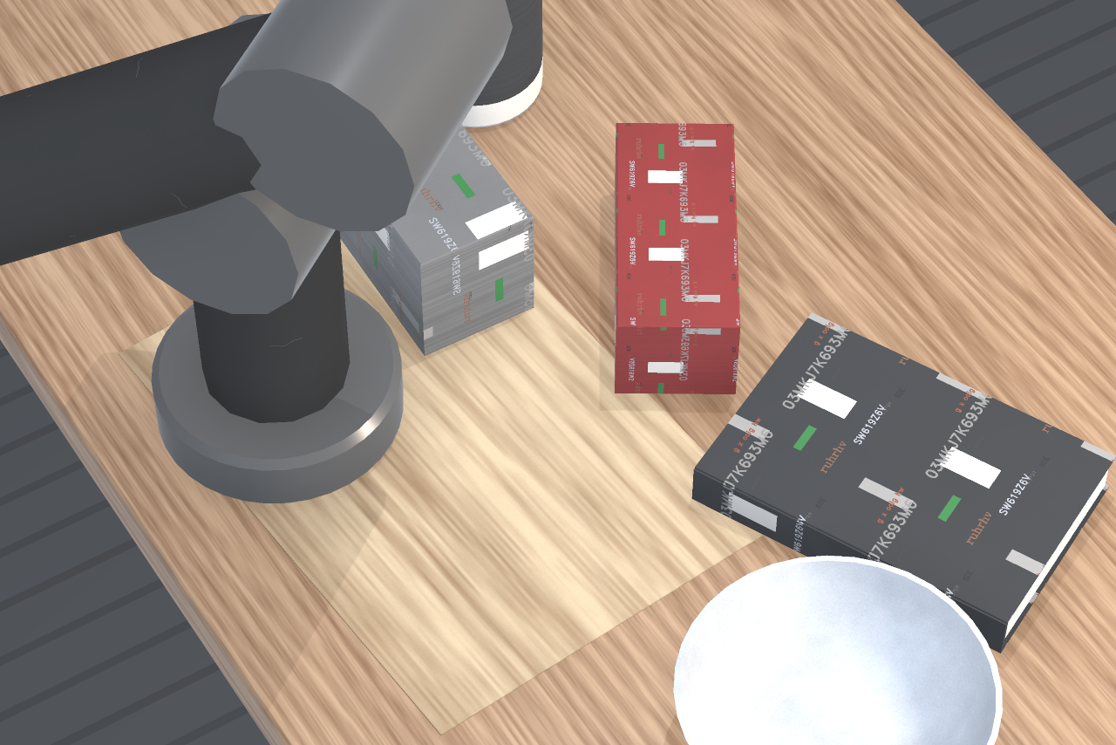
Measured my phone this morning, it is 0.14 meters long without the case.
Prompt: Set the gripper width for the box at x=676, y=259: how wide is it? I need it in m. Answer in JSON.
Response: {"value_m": 0.06}

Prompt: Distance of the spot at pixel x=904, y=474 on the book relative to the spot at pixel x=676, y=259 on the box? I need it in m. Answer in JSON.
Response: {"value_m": 0.16}

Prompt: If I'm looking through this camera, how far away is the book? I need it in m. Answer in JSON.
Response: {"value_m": 1.56}

